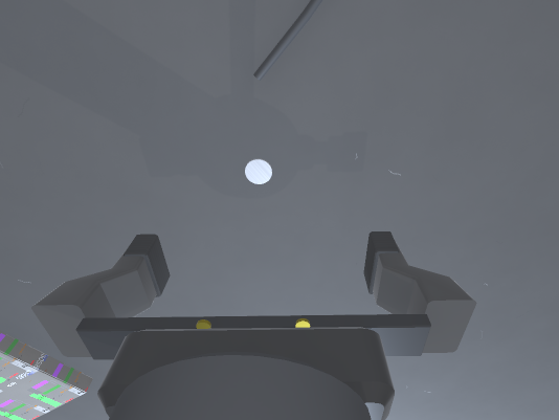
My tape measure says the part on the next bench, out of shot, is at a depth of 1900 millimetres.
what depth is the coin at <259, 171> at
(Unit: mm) 262 millimetres
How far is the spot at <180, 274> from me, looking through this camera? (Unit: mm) 322 millimetres
